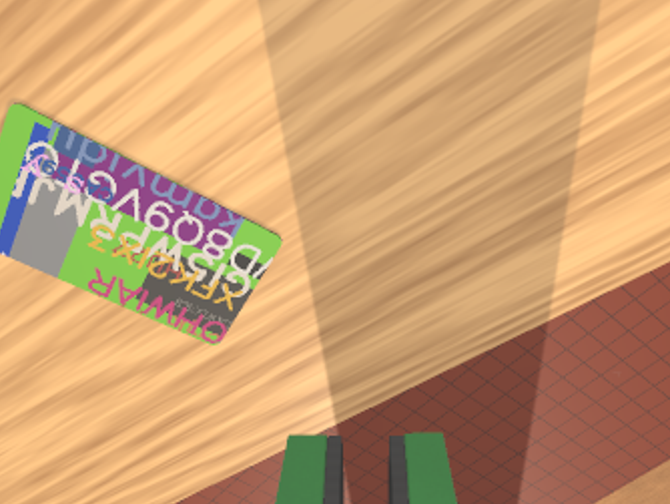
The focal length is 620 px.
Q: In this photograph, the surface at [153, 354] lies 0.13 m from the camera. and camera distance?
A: 0.13 m.
